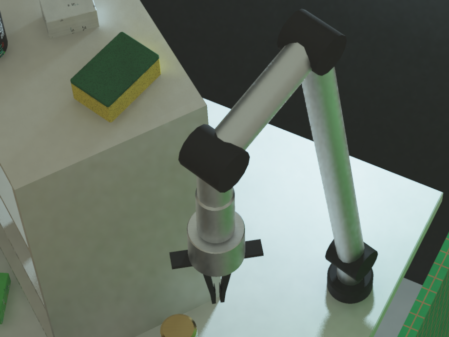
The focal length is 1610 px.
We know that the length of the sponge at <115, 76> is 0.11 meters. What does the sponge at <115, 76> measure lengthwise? The overall length of the sponge at <115, 76> works out to 0.11 meters.
